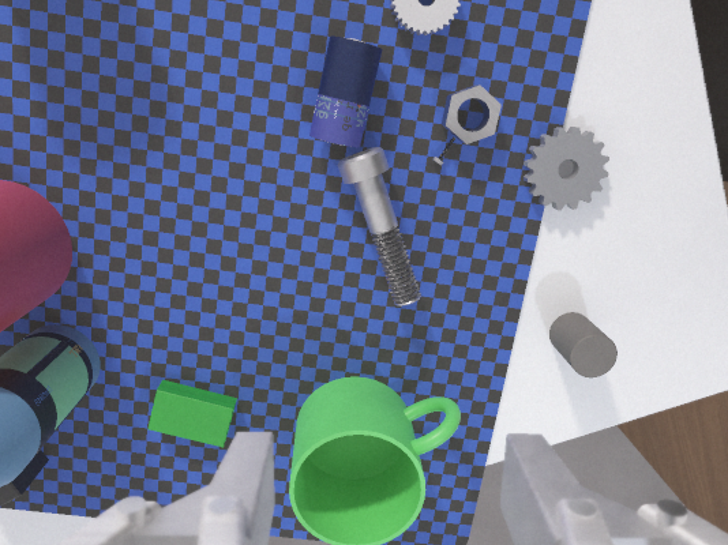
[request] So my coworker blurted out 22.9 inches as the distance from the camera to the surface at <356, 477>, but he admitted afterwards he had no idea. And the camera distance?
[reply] approx. 19 inches
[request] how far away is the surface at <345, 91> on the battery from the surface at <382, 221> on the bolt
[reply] approx. 3.3 inches
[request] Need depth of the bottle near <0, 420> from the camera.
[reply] approx. 13.1 inches
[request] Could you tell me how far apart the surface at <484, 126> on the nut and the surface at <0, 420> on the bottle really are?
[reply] approx. 13 inches
